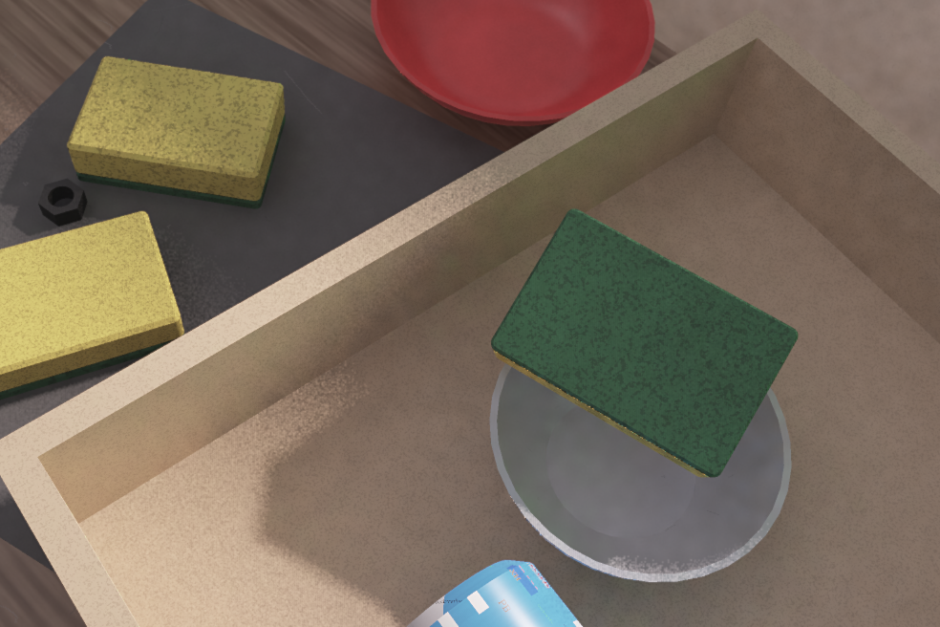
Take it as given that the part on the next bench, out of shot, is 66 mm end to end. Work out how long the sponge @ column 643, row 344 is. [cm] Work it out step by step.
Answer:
Distance from the camera: about 41.7 cm
Endpoints: (528, 278), (757, 408)
Span in pixels = sqrt((757 - 528)^2 + (408 - 278)^2) = 263 px
Focal length: about 1090 px
Real span = distance from the camera * span in pixels / focal length = 41.7 * 263 / 1090 = 10.1 cm
